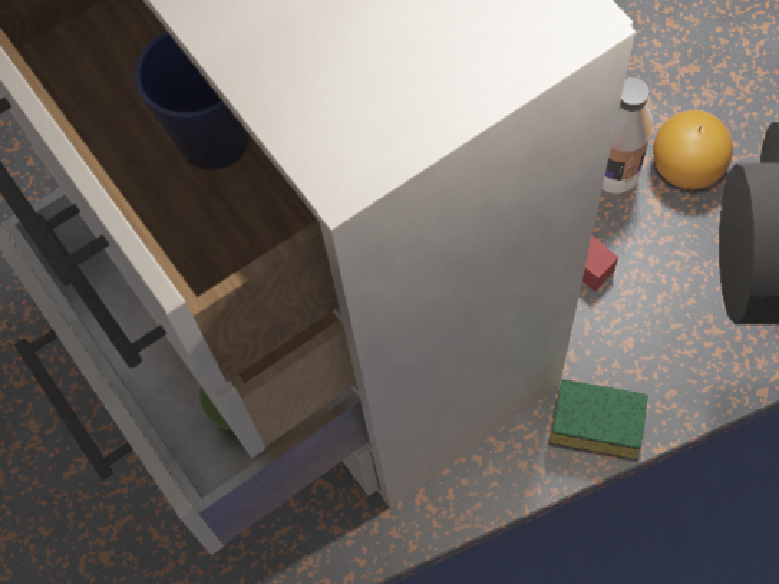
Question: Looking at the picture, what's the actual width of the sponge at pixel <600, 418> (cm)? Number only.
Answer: 8.5

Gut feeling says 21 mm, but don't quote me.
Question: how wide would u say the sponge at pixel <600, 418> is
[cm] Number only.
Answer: 8.5

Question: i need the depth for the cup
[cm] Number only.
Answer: 82.1

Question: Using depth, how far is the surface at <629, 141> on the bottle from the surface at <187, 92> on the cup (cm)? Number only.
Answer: 53

